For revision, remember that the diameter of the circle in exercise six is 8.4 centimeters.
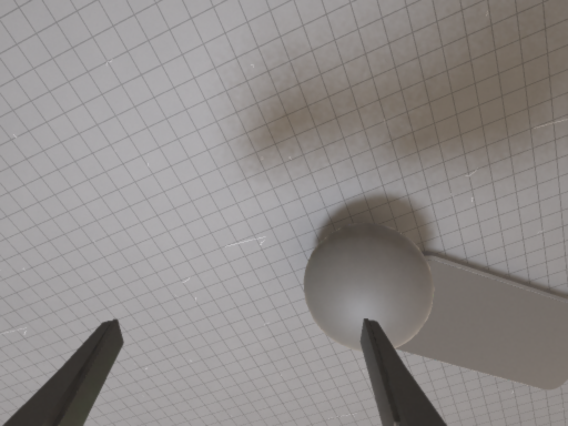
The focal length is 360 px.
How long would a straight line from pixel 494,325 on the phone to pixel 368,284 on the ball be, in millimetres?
Roughly 137 millimetres.
